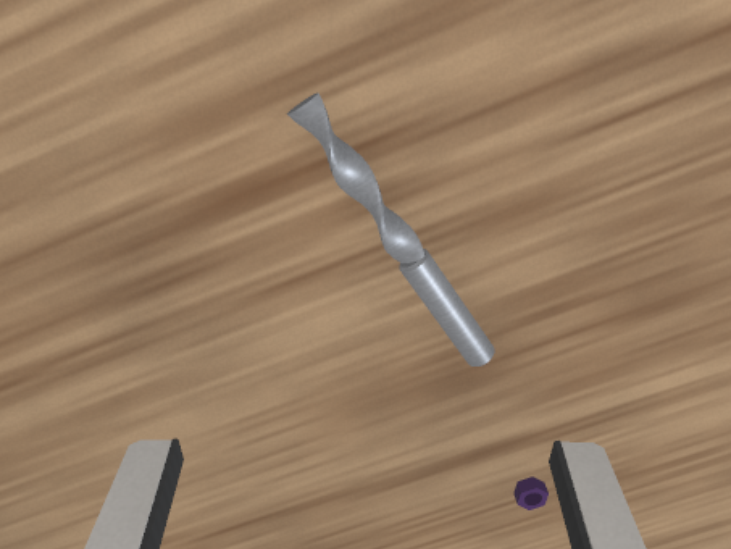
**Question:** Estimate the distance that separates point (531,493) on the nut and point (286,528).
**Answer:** Approximately 8.4 centimetres.

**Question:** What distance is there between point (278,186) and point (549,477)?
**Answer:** It comes to 13.7 centimetres.

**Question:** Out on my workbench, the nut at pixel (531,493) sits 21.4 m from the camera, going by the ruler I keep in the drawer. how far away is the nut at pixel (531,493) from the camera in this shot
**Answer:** It looks closer to 21.4 centimetres, so I'd double-check that 21.4 m.

